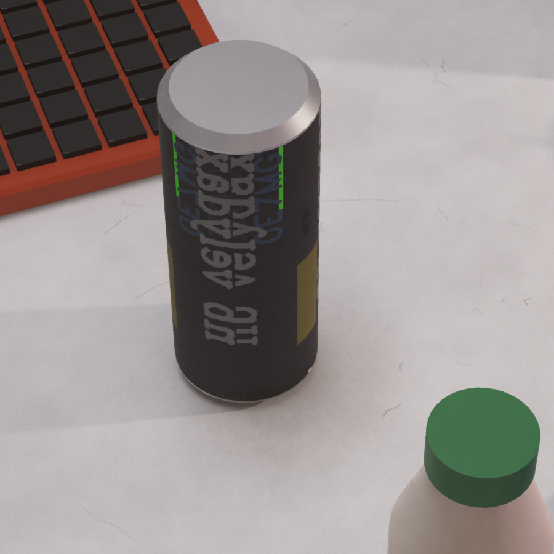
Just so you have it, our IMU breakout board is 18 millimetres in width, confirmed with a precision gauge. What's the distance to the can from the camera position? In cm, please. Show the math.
Real size ≈ 5.2 cm
Edge pixels: (165, 221), (319, 221)
Apparent size = 319 − 165 = 154 px
Focal length ≈ 1900 px
Depth = focal length × real size ÷ apparent size = 1900 × 5.2 ÷ 154 = 64.2 cm
